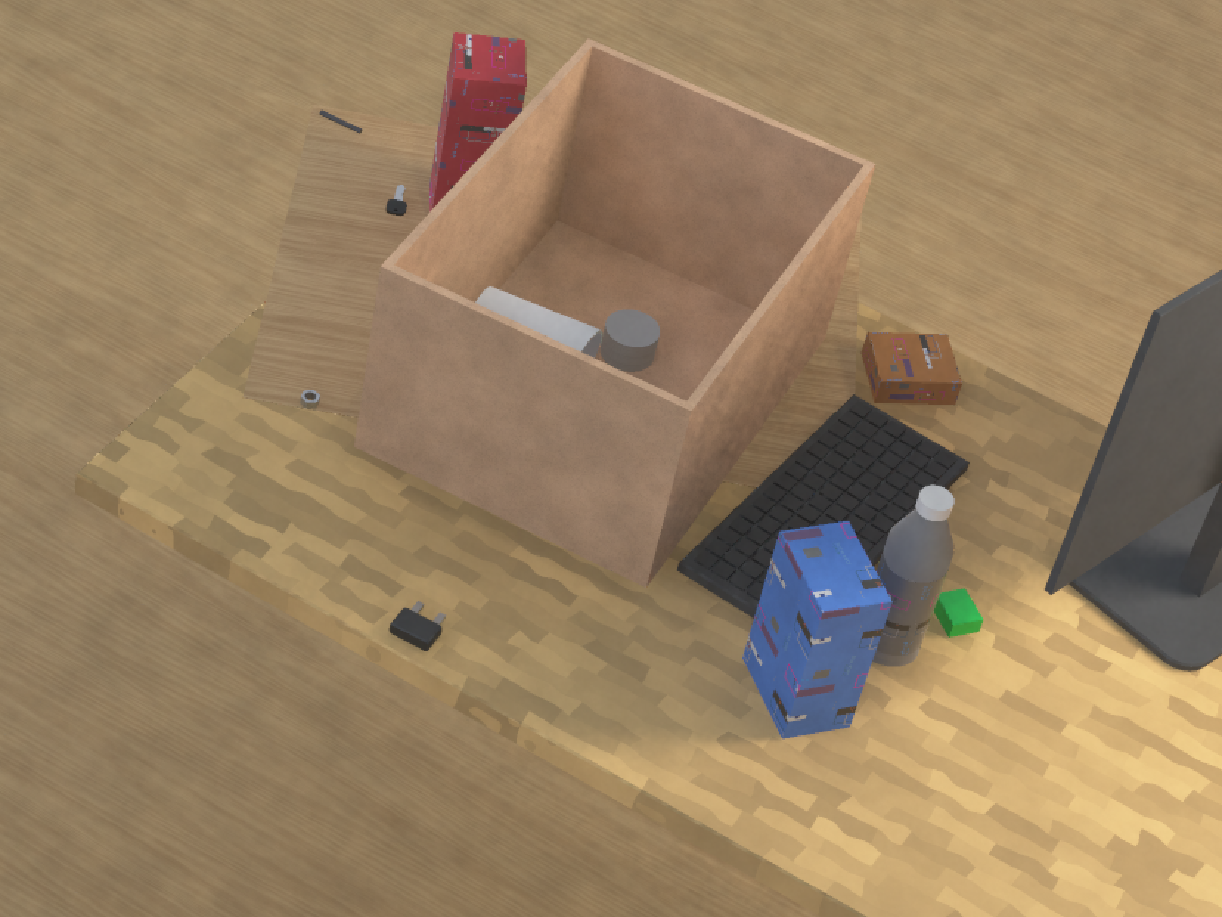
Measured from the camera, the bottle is 2.64 meters away.
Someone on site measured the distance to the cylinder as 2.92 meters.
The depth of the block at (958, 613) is 2.76 meters.
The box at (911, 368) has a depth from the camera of 2.96 meters.
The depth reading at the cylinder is 2.92 meters.
